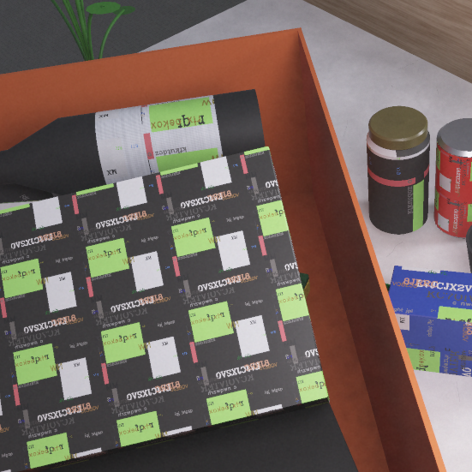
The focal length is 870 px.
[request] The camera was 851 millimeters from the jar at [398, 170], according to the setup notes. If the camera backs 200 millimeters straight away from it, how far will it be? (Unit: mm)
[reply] It works out to 1051 millimeters.
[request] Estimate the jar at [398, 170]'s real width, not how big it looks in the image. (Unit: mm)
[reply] 60 millimeters wide.
